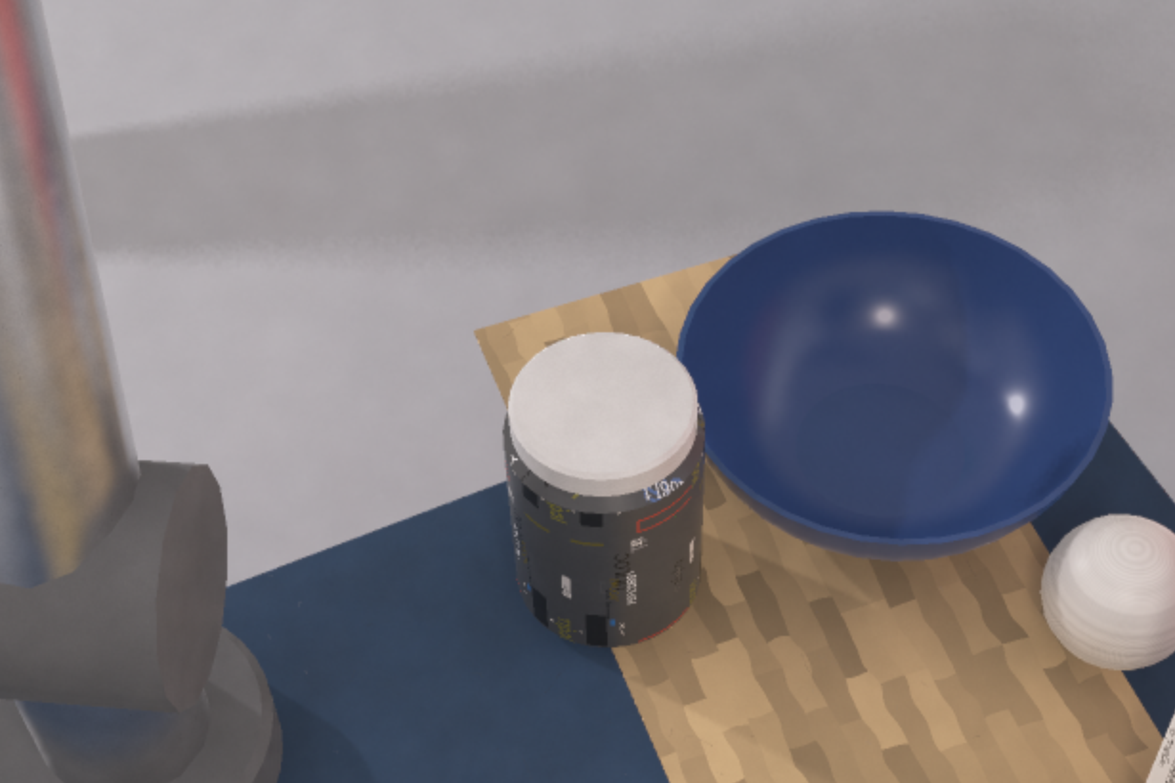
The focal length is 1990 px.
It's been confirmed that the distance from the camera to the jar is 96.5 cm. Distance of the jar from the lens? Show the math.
Depth = 96.5 cm, as given
Answer: 96.5 cm
